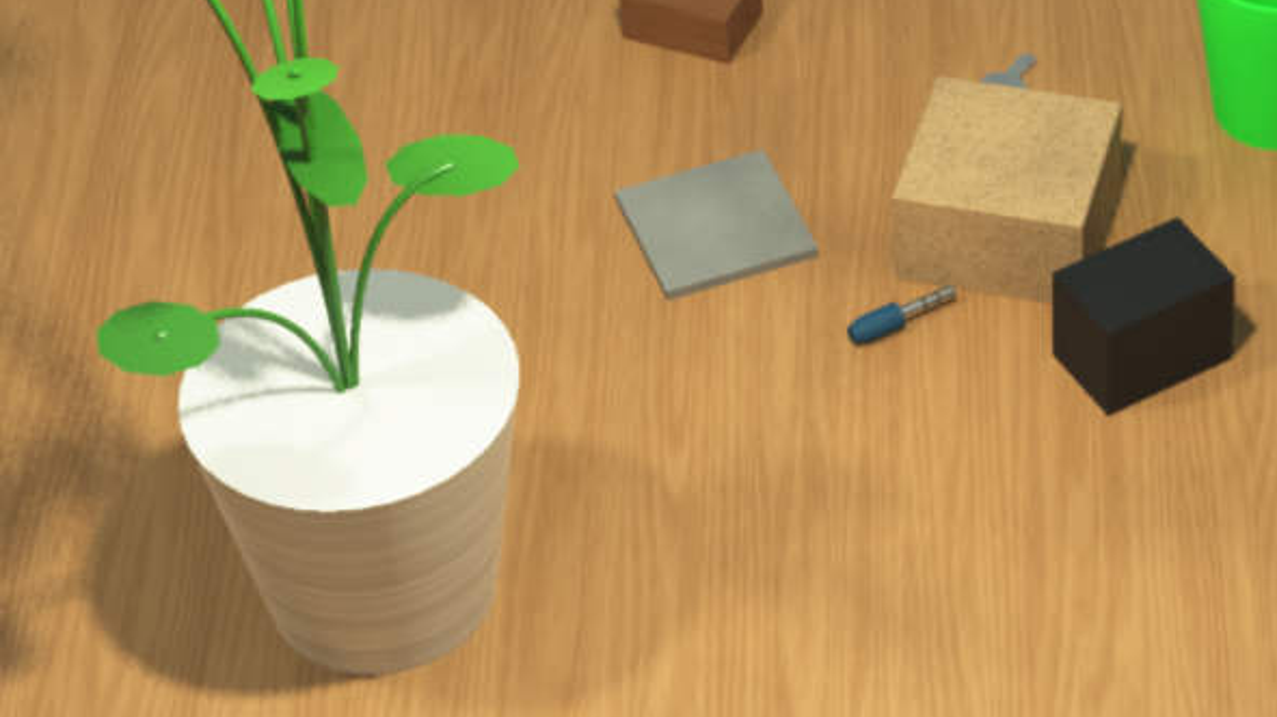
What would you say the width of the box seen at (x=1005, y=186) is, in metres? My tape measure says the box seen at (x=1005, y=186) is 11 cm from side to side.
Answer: I'll go with the given 0.11 m.
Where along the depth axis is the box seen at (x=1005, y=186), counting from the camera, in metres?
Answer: The depth is 1.94 m.
